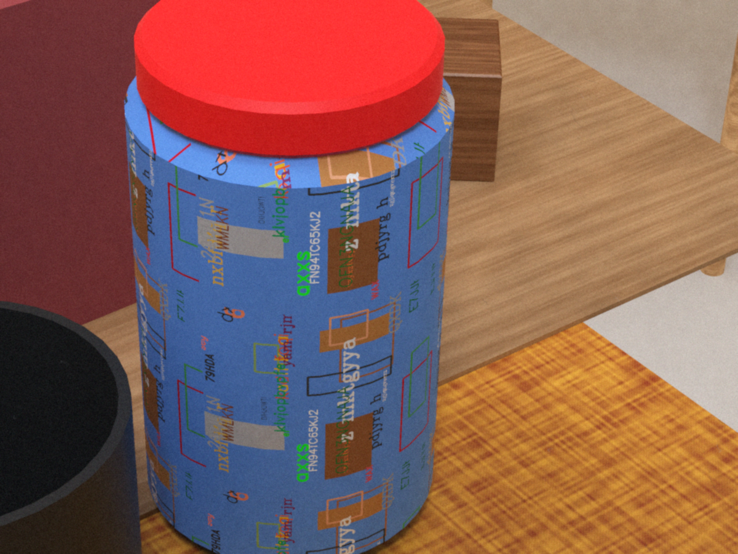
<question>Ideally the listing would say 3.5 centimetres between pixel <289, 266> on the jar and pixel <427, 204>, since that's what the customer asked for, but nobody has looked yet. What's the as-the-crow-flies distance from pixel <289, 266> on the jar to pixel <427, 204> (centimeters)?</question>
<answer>3.9</answer>
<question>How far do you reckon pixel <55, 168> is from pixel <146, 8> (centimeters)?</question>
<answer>5.7</answer>
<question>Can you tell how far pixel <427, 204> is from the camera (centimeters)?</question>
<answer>43.9</answer>
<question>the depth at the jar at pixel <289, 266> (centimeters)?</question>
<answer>42.7</answer>
